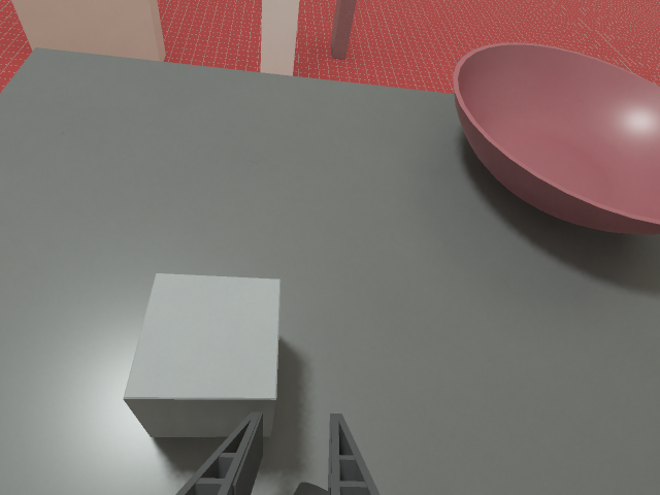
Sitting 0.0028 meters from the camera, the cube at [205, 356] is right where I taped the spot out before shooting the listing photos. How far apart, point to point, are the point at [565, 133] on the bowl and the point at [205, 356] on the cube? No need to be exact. roughly 0.29 meters
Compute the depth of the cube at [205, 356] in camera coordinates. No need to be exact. 0.0028 meters can't be right. It looks like about 0.12 meters.
